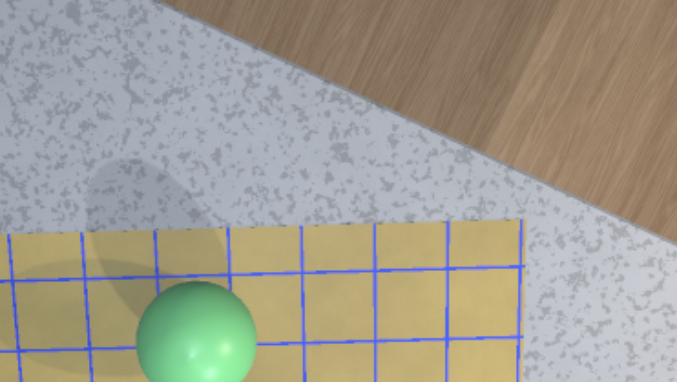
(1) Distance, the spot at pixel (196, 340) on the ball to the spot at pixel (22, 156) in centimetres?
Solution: about 14.6 centimeters
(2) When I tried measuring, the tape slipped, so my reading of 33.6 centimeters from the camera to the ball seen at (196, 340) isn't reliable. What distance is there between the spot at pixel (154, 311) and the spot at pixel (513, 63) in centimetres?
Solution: about 91.9 centimeters
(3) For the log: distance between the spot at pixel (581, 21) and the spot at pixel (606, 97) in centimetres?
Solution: about 12.3 centimeters
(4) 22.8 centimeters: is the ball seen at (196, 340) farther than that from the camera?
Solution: yes
